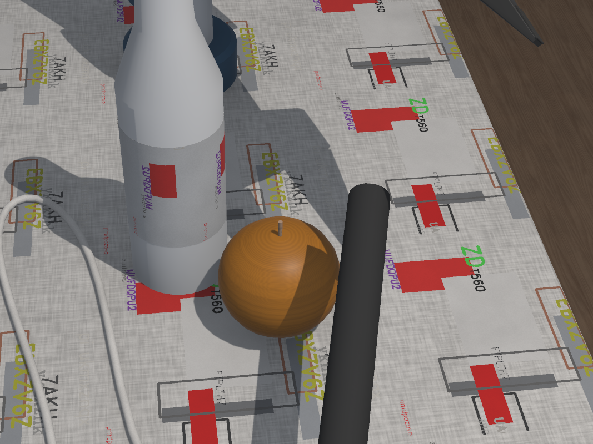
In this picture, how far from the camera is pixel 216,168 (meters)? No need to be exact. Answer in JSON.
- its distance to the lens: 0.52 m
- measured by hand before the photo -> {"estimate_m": 0.52}
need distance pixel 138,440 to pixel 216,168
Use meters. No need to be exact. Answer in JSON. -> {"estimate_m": 0.12}
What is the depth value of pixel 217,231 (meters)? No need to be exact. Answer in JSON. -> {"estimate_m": 0.54}
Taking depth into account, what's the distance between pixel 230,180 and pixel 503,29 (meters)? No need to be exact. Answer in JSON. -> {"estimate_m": 1.39}
